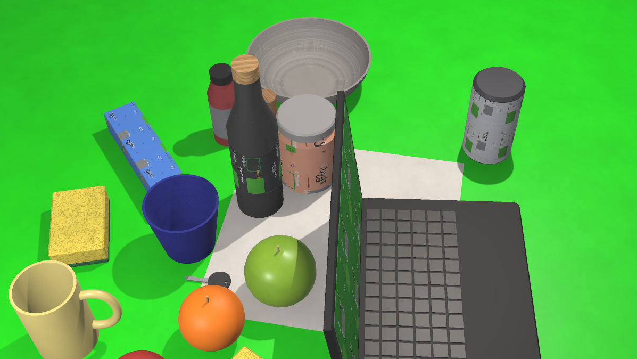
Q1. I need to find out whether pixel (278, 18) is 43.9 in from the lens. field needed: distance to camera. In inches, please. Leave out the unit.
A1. 50.7

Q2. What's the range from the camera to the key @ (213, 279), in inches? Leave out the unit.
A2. 37.5

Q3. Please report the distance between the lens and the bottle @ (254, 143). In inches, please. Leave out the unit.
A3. 36

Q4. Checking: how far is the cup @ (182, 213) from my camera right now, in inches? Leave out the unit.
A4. 39.2

